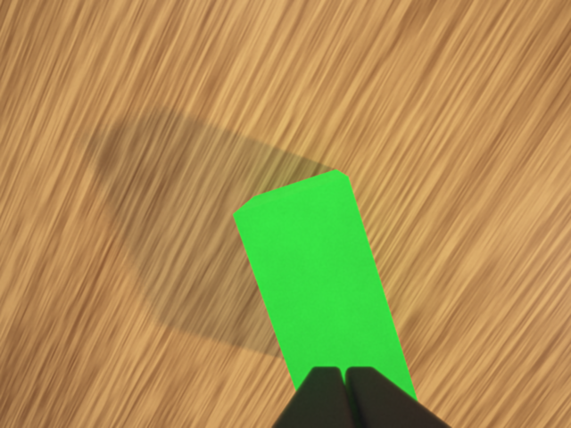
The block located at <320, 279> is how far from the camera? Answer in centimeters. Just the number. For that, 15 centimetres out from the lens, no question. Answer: 15
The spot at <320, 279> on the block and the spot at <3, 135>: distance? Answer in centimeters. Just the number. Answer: 19.1
